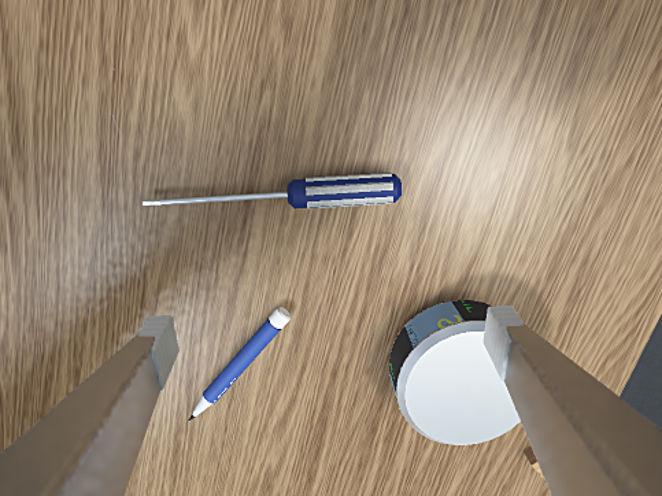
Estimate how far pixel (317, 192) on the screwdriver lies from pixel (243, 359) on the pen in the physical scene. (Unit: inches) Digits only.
4.5
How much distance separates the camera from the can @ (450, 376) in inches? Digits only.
10.7
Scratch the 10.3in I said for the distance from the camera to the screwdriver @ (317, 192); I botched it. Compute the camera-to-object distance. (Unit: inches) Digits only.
9.8
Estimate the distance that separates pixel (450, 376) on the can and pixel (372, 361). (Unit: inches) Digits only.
2.1
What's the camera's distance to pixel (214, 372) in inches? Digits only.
11.9
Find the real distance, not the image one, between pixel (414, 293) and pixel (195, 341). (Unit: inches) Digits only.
5.4
